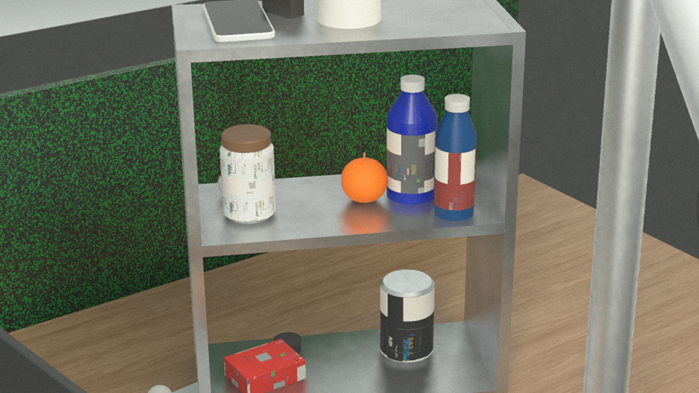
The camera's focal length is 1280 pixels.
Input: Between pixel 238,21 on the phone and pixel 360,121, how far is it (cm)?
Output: Roughly 69 cm
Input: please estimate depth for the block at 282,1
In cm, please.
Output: Roughly 154 cm
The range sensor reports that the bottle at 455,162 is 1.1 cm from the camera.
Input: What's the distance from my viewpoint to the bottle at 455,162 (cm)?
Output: That 1.1 cm doesn't fit this picture. I'd estimate 156 cm.
